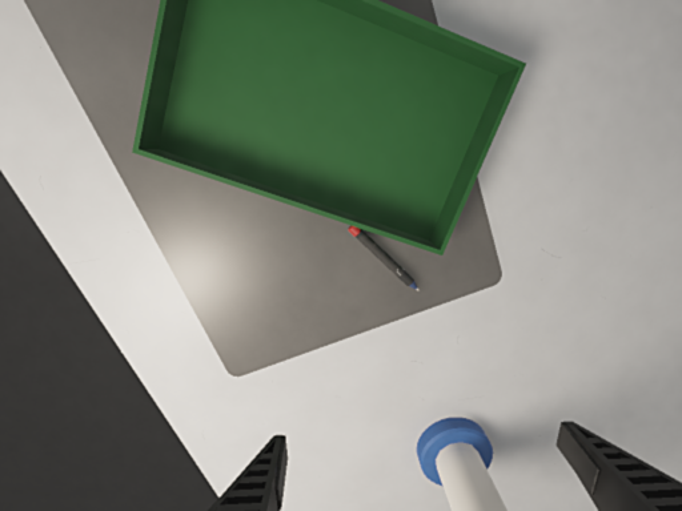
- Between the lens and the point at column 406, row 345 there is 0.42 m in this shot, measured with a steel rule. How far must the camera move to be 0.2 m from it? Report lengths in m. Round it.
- 0.22 m
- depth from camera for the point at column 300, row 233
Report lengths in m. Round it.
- ~0.38 m
